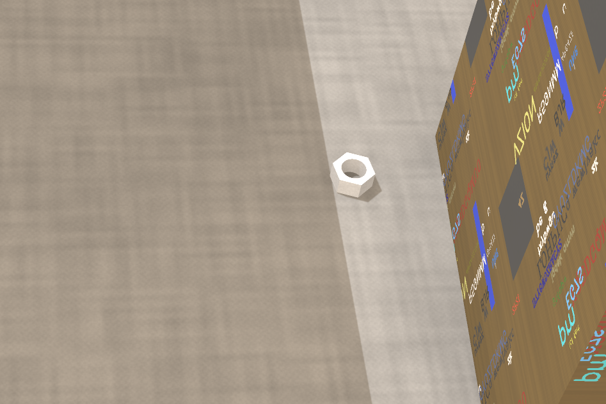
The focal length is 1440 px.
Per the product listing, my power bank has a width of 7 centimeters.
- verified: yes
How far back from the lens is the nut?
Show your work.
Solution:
Real size ≈ 1.4 cm
Edge pixels: (331, 169), (373, 180)
Size in the image = sqrt((373 - 331)^2 + (180 - 169)^2) = 43 px
Depth = focal length * real size / size in the image = 1440 * 1.4 / 43 = 46.9 cm
